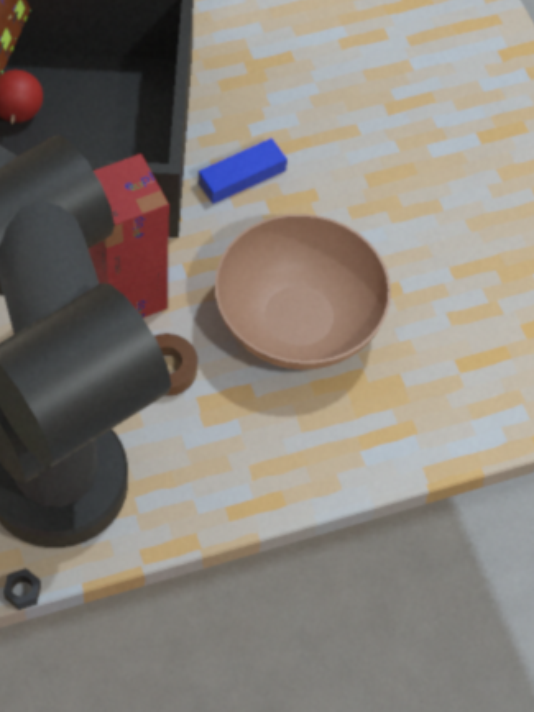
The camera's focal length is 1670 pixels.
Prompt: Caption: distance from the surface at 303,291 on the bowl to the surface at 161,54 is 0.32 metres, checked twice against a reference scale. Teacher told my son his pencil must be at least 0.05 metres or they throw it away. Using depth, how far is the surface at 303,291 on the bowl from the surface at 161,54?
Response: 0.32 metres.

